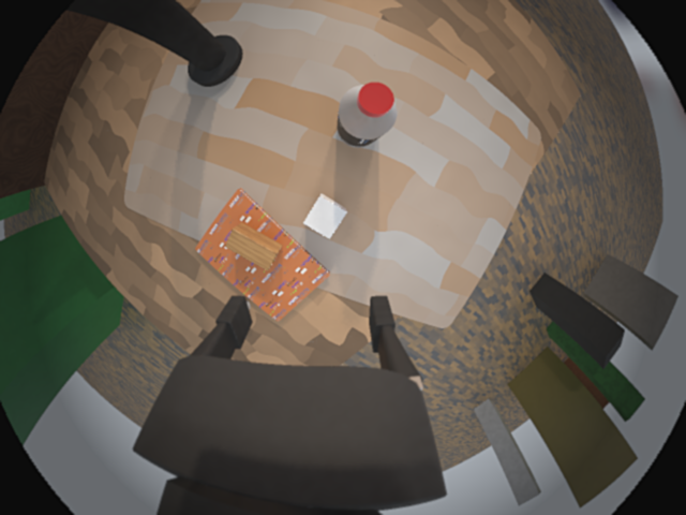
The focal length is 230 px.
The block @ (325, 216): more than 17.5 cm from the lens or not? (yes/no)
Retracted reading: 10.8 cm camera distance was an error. Yes
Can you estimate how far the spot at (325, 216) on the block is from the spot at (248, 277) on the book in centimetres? Around 16.1 cm
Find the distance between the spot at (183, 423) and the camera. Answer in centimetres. Around 3.7 cm
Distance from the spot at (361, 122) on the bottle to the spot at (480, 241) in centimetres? Around 29.6 cm
